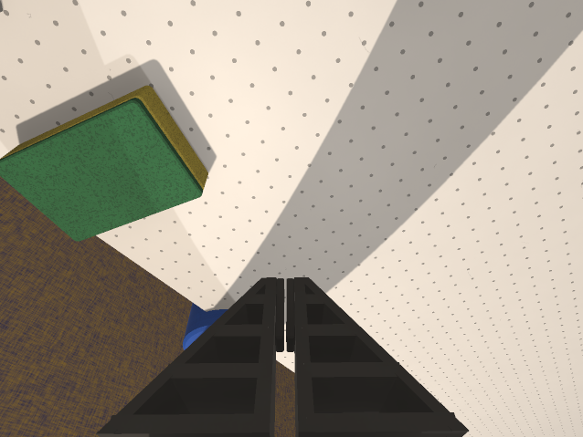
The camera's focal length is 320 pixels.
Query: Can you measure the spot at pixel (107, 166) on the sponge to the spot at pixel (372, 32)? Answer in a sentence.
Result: A straight line from the spot at pixel (107, 166) on the sponge to the spot at pixel (372, 32) would be 170 mm long.
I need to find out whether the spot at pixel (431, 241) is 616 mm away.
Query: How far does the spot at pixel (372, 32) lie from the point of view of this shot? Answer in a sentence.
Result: Along the camera's viewing axis, the spot at pixel (372, 32) is 177 mm out.
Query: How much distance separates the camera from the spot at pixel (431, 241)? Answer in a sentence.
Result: Seen from the camera, the spot at pixel (431, 241) lies at a depth of 281 mm.
